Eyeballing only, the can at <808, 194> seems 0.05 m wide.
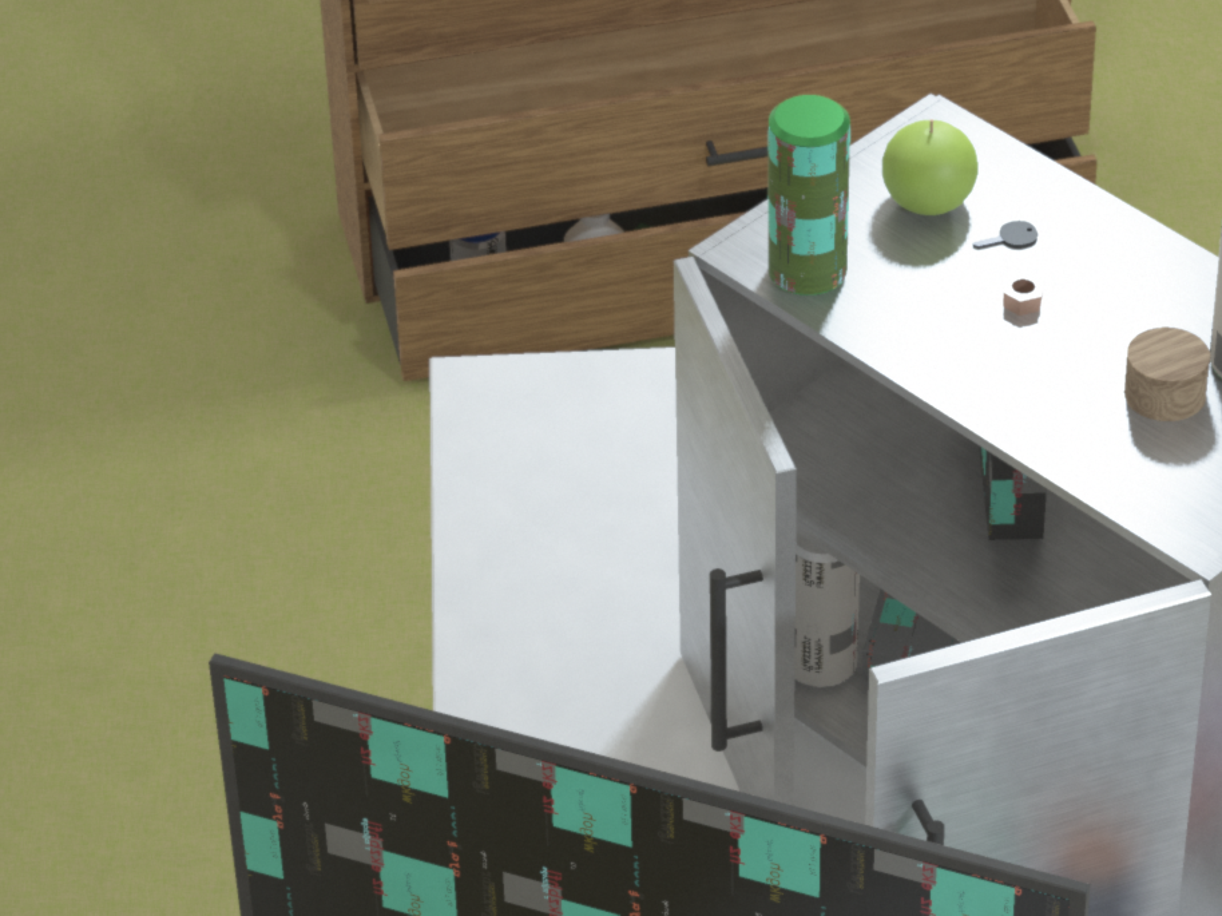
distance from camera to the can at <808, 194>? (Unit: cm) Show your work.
Actual span ≈ 5.2 cm
Edges: (769, 194), (848, 195)
Span in pixels = √((848 − 769)² + (195 − 194)²) = 79 px
Focal length ≈ 4120 px
Distance from the camera = focal length × actual span ÷ span in pixels = 4120 × 5.2 ÷ 79 = 271.2 cm
